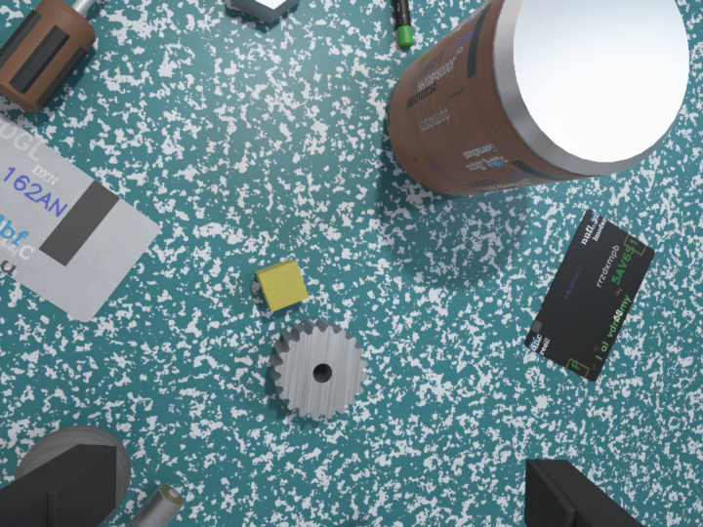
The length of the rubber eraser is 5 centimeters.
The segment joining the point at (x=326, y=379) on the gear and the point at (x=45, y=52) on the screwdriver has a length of 18 centimeters.
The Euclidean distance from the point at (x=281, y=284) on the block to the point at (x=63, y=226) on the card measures 10 centimeters.
